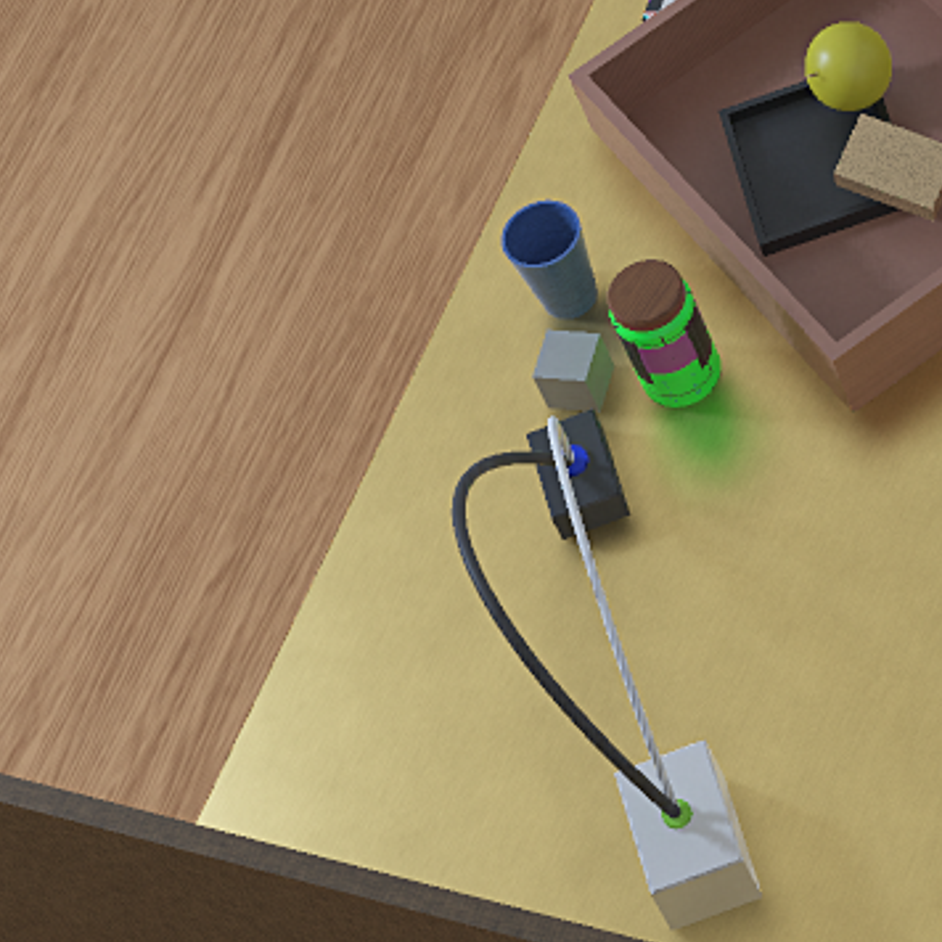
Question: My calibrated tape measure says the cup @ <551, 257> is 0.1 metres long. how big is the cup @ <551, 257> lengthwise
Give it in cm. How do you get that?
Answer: True size = 10.0 cm (your figure)
So the length is 10.0 cm.
